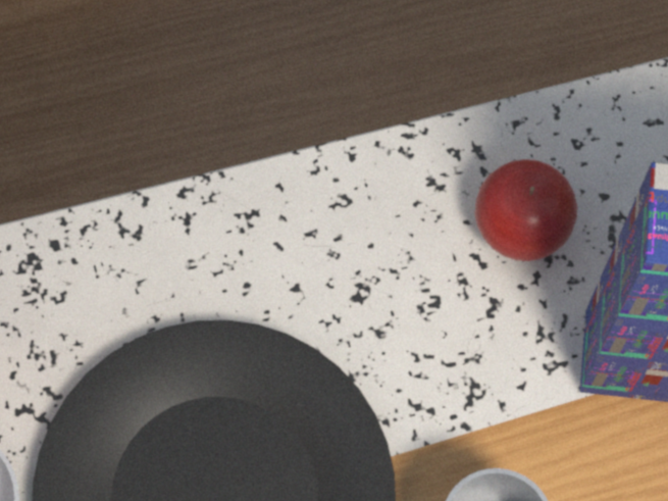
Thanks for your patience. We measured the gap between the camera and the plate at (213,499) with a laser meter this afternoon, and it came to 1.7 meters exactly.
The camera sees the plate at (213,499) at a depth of 1.7 meters.
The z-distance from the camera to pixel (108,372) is 1.7 meters.
